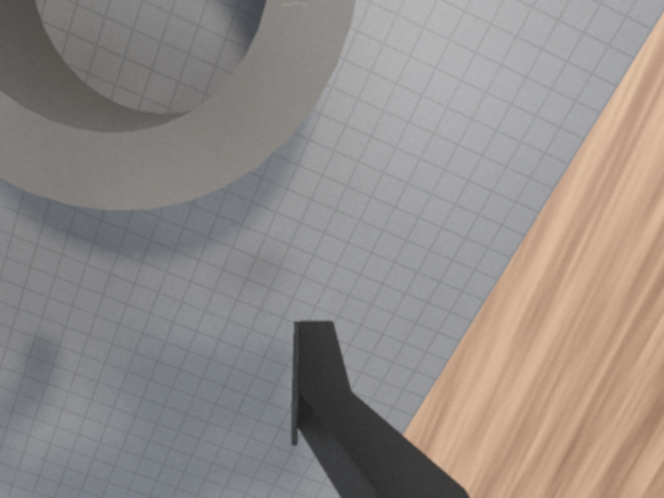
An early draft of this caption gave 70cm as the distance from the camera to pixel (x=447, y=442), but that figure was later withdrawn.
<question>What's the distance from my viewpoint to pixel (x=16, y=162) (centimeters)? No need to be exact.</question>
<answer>11</answer>
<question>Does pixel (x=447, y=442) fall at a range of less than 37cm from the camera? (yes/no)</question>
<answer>yes</answer>
